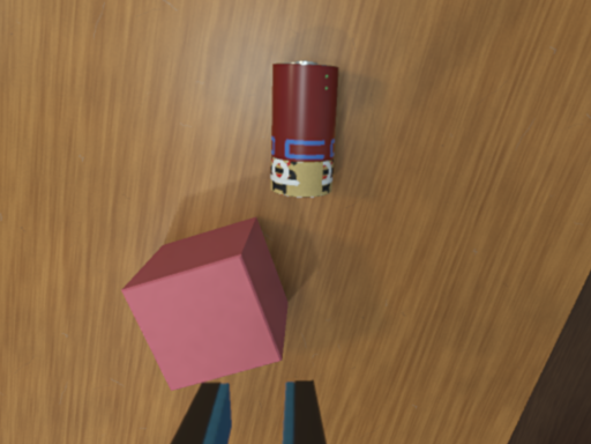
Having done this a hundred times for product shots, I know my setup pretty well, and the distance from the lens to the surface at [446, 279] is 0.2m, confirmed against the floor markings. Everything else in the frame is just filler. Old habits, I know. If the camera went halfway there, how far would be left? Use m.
0.1m

